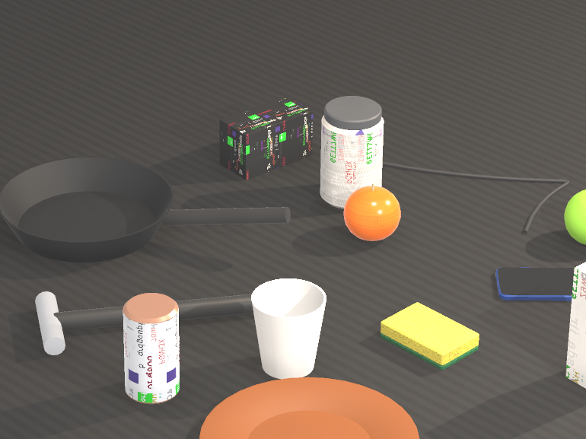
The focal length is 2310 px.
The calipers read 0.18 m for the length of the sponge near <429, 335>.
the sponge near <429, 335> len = 0.18 m
